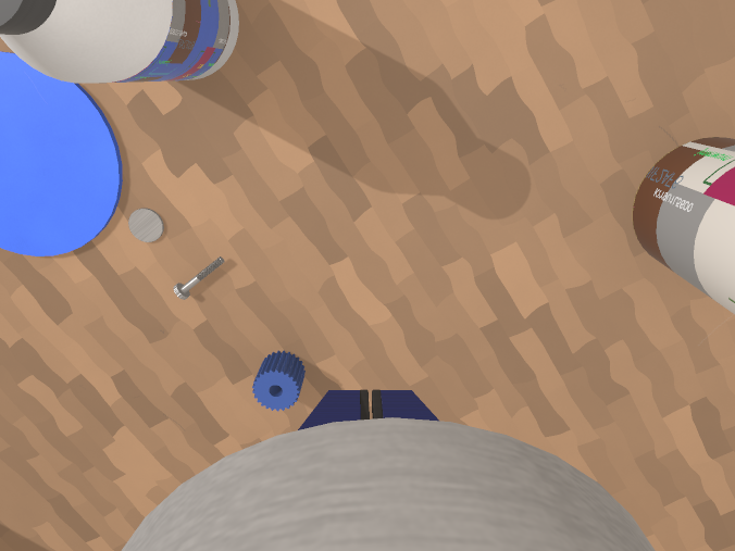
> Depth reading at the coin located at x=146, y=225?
~28.9 cm
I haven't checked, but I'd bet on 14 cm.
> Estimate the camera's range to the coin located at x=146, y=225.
~28.9 cm
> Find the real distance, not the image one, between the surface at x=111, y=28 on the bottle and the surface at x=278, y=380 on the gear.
~19.1 cm
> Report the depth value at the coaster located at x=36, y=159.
~27.7 cm
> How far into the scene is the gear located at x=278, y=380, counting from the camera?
~29.6 cm
